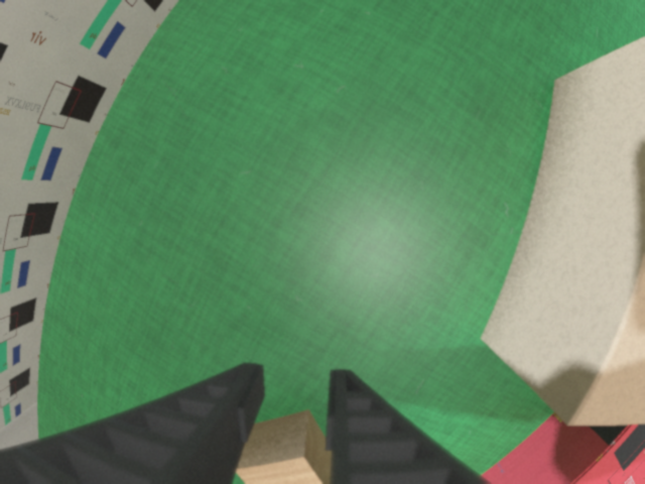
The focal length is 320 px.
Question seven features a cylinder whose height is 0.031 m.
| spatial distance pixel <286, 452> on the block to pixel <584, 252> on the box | 0.1 m. |
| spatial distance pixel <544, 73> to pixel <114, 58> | 0.41 m. |
